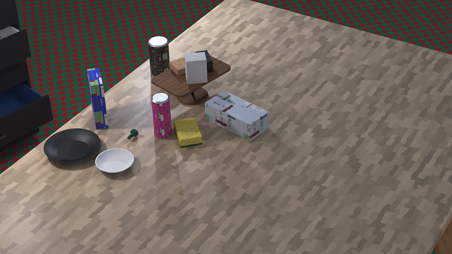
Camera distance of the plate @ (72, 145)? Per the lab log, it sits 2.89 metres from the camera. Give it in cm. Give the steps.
Distance from the camera = 289.0 cm (from the question)
Answer: 289.0 cm
